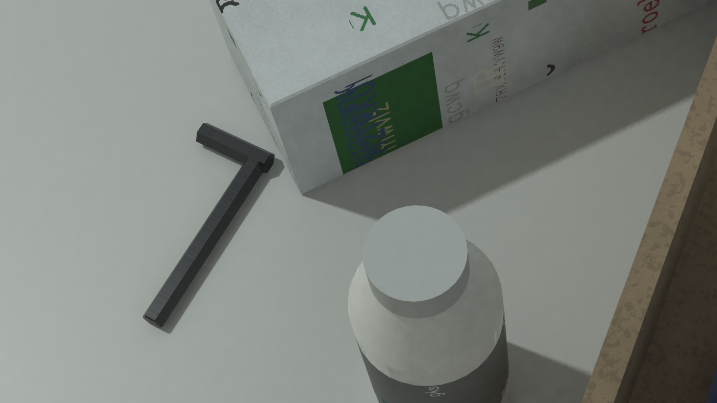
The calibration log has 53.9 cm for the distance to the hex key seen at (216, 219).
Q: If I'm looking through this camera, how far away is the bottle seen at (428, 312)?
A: 40.5 cm.
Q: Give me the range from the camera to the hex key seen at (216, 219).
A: 53.9 cm.
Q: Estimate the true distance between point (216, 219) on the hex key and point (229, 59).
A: 7.7 cm.
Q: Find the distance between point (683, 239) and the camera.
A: 49.6 cm.
